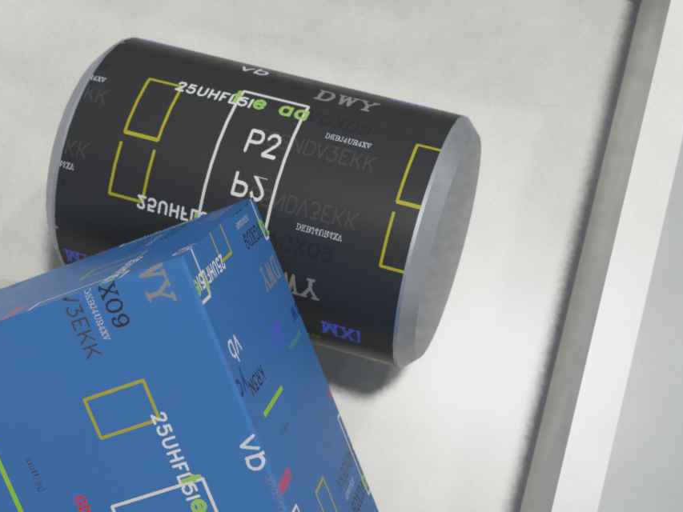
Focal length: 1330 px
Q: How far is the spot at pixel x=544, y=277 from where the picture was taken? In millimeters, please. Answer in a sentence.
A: The spot at pixel x=544, y=277 sits 442 millimetres from the camera.
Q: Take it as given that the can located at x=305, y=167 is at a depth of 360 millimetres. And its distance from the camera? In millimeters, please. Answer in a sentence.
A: The can located at x=305, y=167 is at a depth of 360 millimetres.
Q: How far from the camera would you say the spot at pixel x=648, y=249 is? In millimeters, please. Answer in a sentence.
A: The z-distance from the camera to the spot at pixel x=648, y=249 is 379 millimetres.
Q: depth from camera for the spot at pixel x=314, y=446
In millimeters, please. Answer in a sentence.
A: The camera depth at the spot at pixel x=314, y=446 is 337 millimetres.
